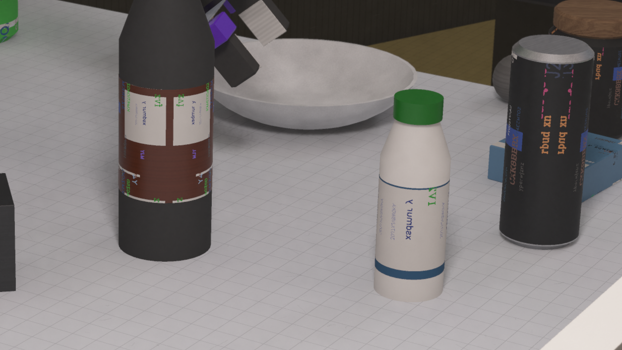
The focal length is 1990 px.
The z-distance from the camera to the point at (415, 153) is 1.19 m.
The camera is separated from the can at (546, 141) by 1.277 m.
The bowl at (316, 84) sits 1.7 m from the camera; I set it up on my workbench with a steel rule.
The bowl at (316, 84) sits 1.7 m from the camera.
